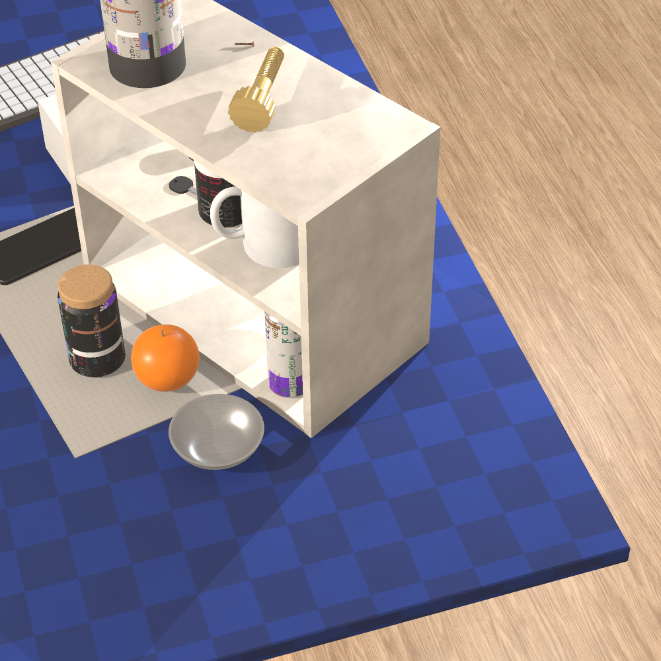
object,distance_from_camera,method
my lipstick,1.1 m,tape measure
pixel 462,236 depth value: 3.1 m.
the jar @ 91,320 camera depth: 1.9 m.
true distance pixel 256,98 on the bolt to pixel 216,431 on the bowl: 0.4 m.
